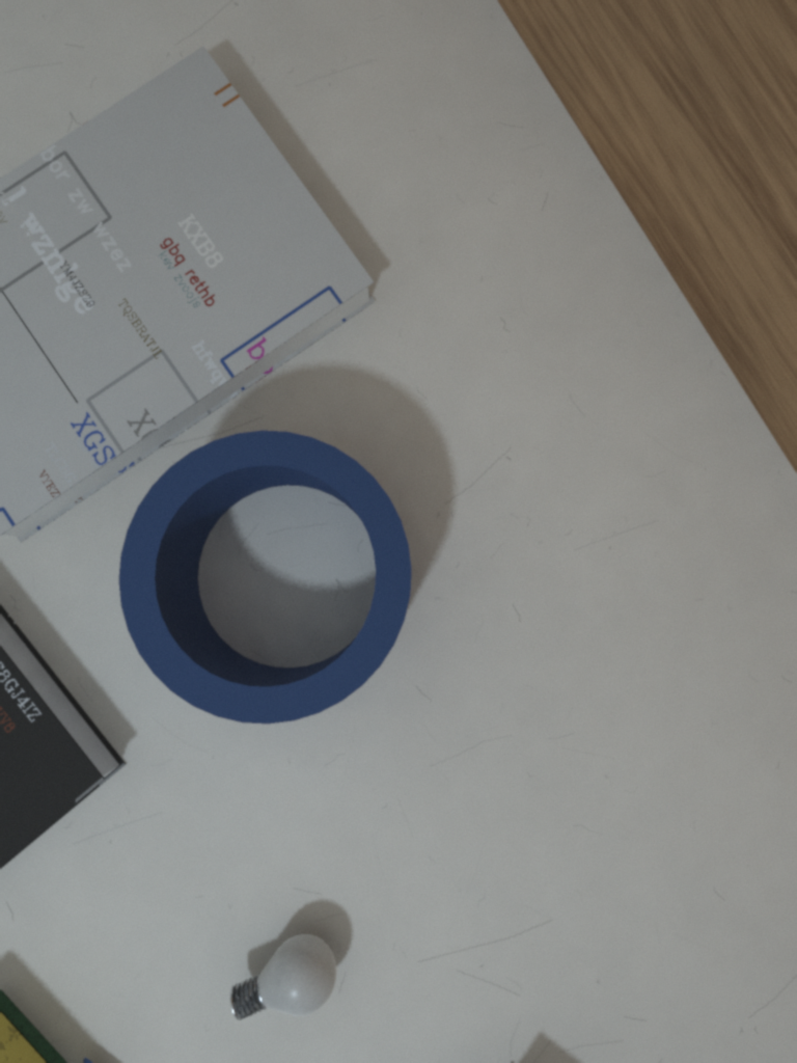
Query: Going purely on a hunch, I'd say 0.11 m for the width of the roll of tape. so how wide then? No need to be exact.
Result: Roughly 0.1 m.
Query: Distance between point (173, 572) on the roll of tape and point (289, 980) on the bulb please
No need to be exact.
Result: Roughly 0.15 m.
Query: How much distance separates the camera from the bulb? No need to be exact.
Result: Roughly 0.23 m.
